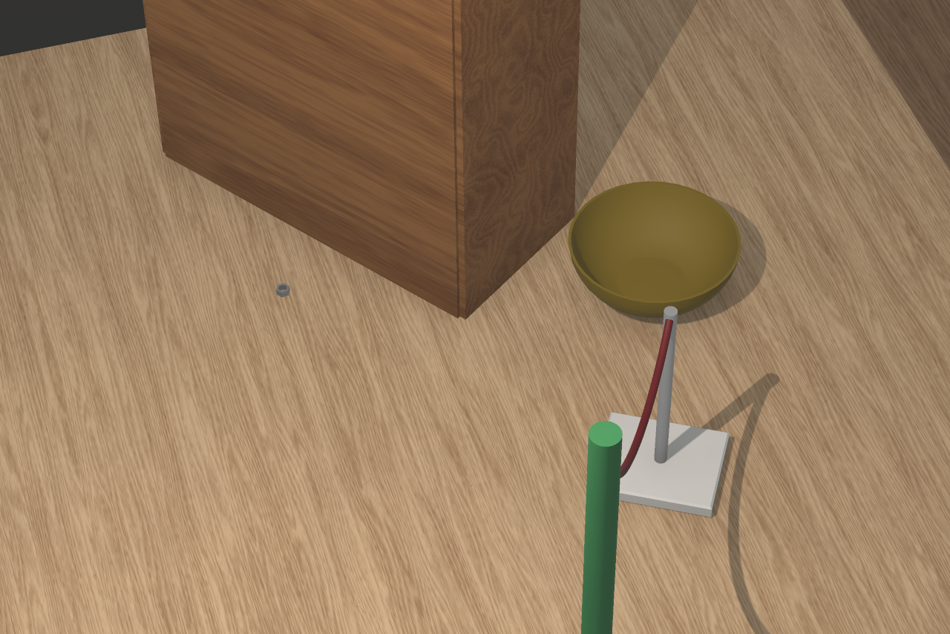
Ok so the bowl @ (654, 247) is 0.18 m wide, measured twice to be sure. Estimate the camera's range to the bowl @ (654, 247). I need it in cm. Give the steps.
Physical size ≈ 18.0 cm (given)
Edges: (569, 249), (740, 249)
Size in the image = 740 - 569 = 171 px
Focal length ≈ 2520 px
Depth = focal length × physical size / size in the image = 2520 × 18.0 / 171 = 265.3 cm
